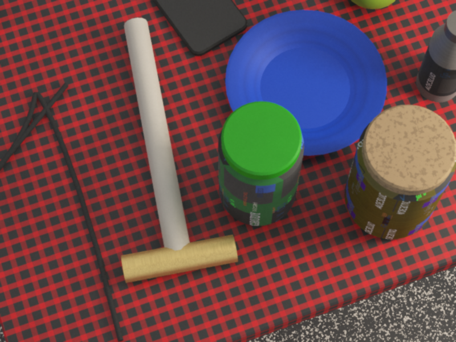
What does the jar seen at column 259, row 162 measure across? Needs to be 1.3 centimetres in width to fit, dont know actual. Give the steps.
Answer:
Depth ≈ 95.3 cm
Edges: (218, 163), (301, 163)
Size in pixels = 301 - 218 = 83 px
Focal length ≈ 1060 px
True size = depth · size in pixels / focal length = 95.3 · 83 / 1060 = 7.5 cm
